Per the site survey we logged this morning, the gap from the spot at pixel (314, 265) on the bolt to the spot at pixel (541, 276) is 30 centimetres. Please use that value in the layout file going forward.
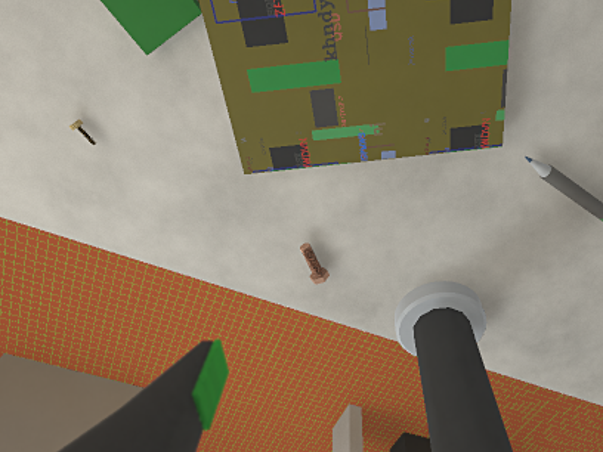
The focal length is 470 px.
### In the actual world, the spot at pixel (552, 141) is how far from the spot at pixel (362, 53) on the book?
23.2 centimetres

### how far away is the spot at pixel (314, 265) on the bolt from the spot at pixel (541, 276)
30 centimetres

